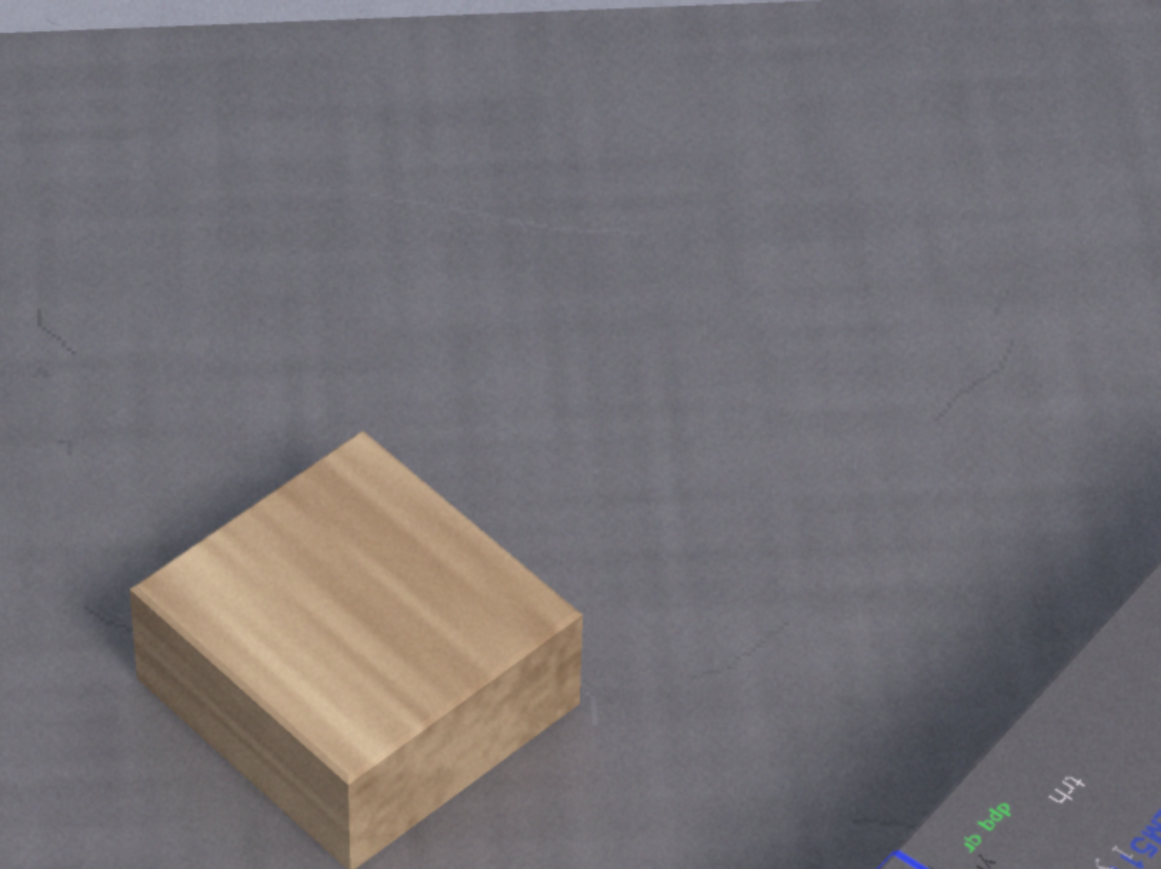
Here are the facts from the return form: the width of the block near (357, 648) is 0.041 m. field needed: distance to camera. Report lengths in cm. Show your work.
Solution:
Physical span ≈ 4.1 cm (given)
Opposite edges: (224, 523), (492, 767)
Span in pixels = √((492 - 224)² + (767 - 523)²) = 362 px
Focal length ≈ 4690 px
Depth = focal length × physical span / span in pixels = 4690 × 4.1 / 362 = 53.1 cm
